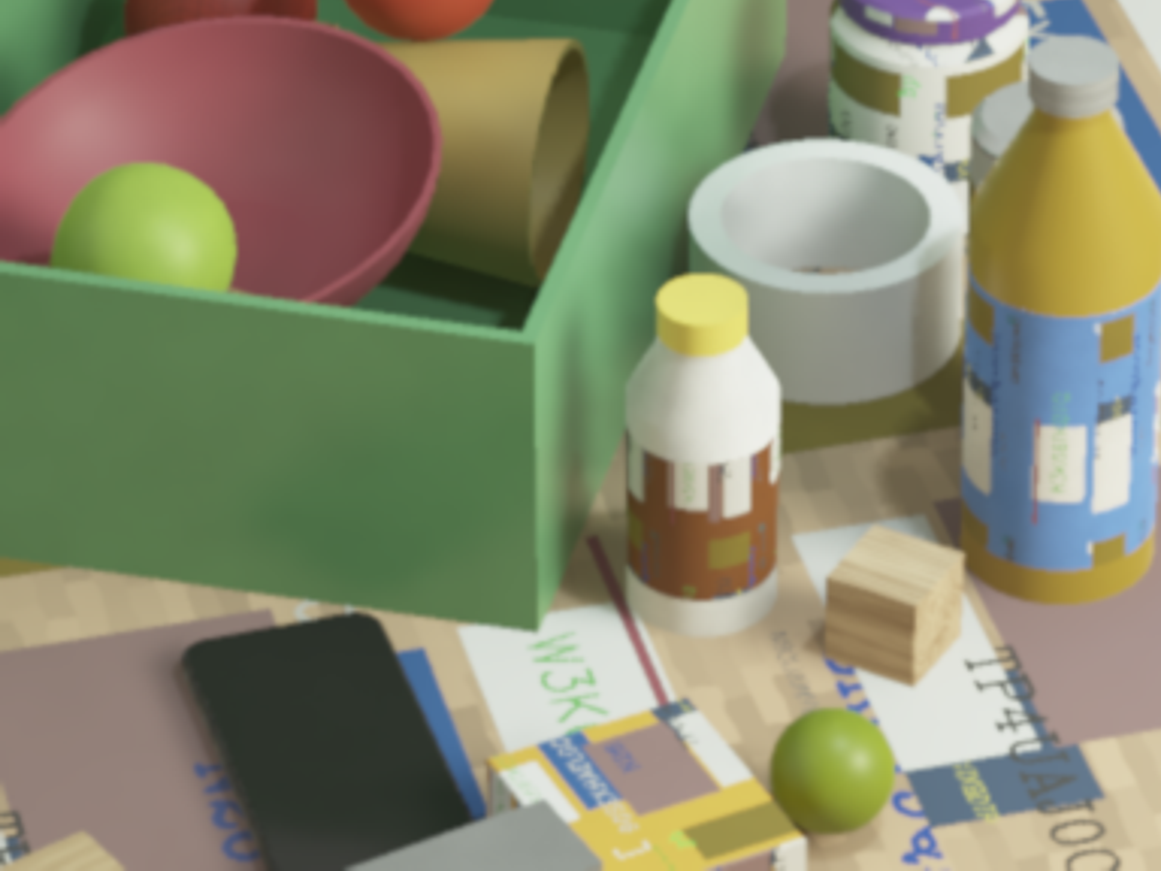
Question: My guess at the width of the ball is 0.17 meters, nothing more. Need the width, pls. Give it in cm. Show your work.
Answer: Depth ≈ 240.5 cm
Edge pixels: (769, 771), (893, 771)
Span in the image = 893 - 769 = 124 px
Focal length ≈ 7370 px
Real span = depth × span in the image / focal length = 240.5 × 124 / 7370 = 4.0 cm
